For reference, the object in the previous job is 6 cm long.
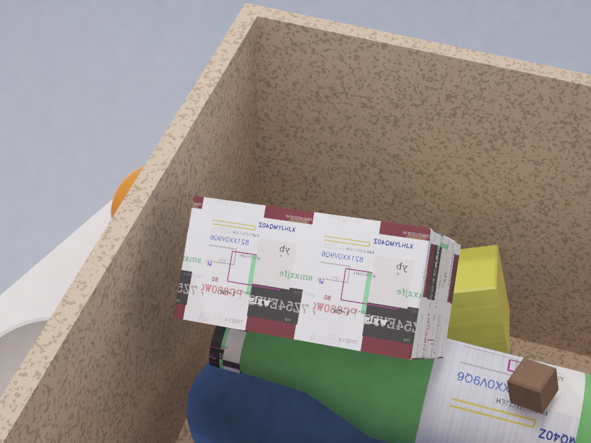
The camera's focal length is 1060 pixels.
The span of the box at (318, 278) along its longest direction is 13.1 cm.
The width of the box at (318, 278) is 5.8 cm.
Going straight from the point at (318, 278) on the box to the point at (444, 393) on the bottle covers 10 cm.
